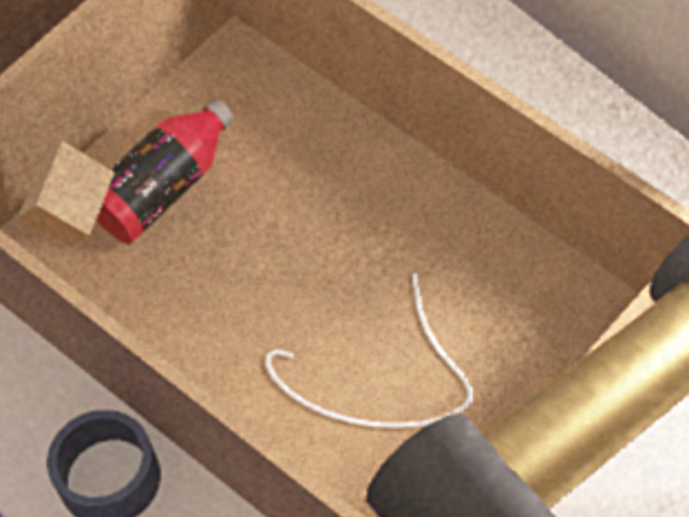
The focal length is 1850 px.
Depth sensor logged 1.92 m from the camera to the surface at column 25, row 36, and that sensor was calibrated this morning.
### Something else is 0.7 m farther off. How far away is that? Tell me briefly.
That comes to 2.62 m.

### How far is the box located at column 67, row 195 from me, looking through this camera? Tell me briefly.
1.49 m from the camera.

